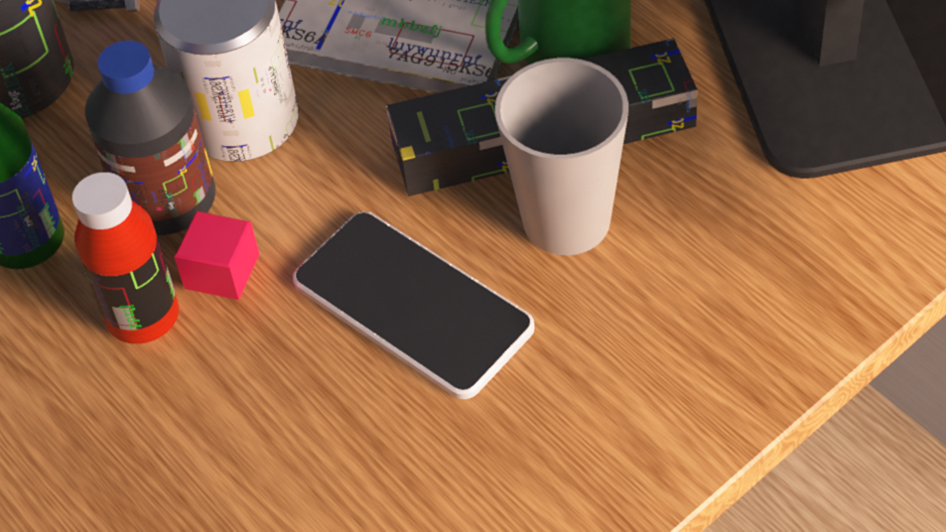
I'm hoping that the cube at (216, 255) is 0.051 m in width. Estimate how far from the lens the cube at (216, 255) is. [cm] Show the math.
Physical size: about 4.7 cm
Opposite edges: (178, 247), (254, 263)
Apparent size = sqrt((254 - 178)^2 + (263 - 247)^2) = 78 px
Focal length: about 1860 px
Distance from the camera = focal length * physical size / apparent size = 1860 * 4.7 / 78 = 112.1 cm
